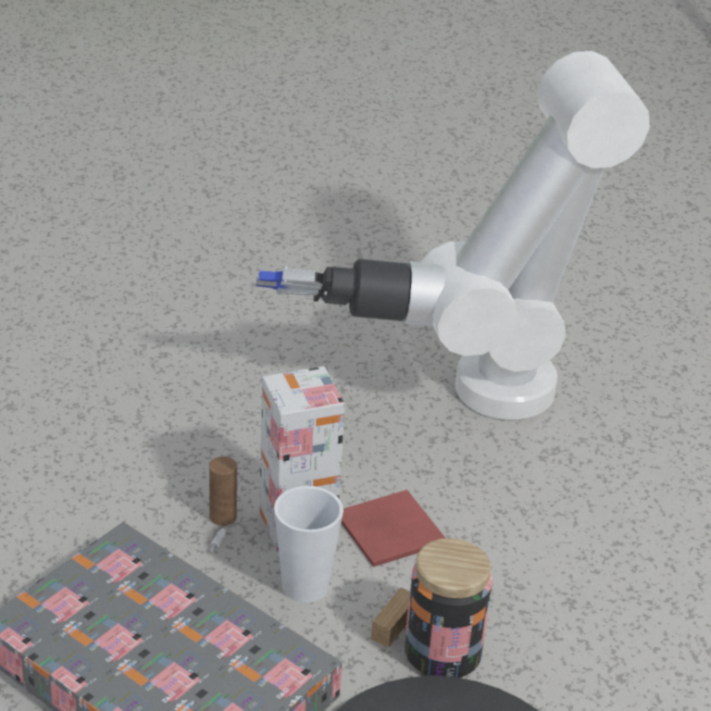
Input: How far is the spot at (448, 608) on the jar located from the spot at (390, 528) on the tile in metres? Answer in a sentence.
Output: Going straight from the spot at (448, 608) on the jar to the spot at (390, 528) on the tile covers 0.25 m.
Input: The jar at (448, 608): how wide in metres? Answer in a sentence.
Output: The span of the jar at (448, 608) from edge to edge is 0.08 m.
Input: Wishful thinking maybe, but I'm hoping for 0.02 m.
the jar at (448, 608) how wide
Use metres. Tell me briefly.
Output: The jar at (448, 608) has a width of 0.08 m.
